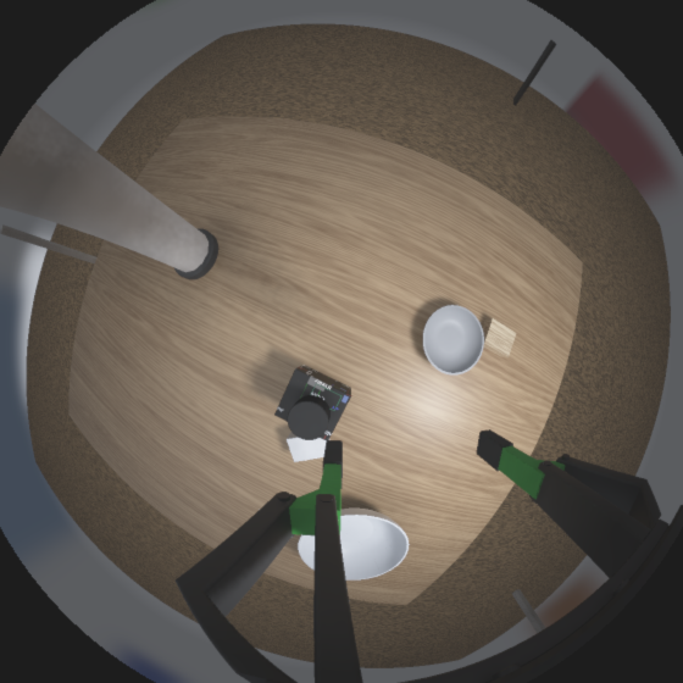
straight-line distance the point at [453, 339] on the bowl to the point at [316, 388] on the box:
21.1 cm
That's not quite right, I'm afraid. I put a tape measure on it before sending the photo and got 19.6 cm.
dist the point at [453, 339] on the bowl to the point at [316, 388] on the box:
19.6 cm
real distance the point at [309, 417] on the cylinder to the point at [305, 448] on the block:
8.6 cm
